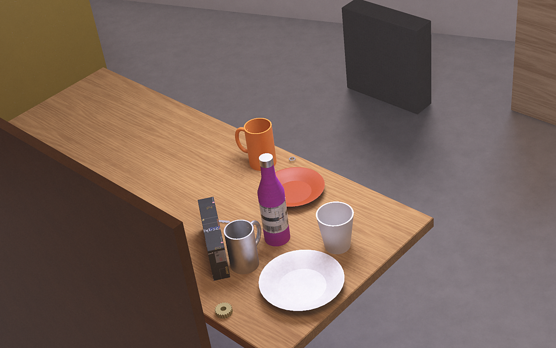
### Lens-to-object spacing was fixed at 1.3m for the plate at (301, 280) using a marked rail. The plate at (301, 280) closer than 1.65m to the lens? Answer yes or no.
Yes

